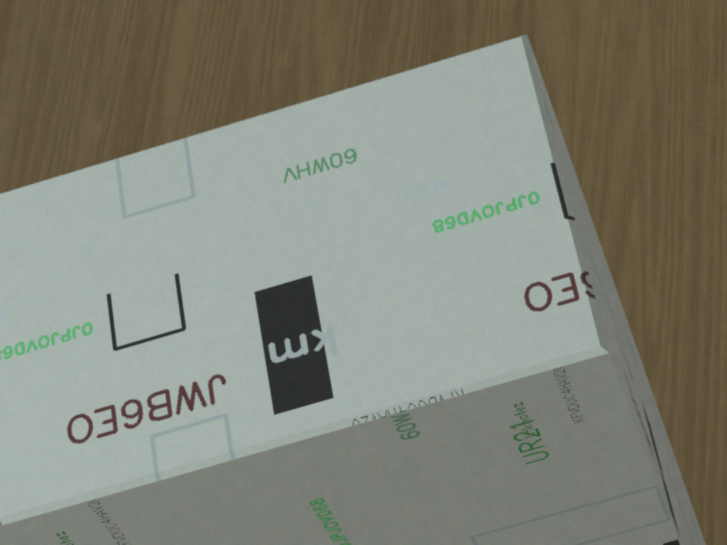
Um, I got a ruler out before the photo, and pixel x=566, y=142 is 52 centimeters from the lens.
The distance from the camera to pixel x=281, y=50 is 55 centimeters.
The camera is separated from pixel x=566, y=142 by 52 centimeters.
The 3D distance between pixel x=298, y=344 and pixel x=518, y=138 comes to 3 centimeters.
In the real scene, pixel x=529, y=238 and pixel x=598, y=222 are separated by 27 centimeters, point to point.
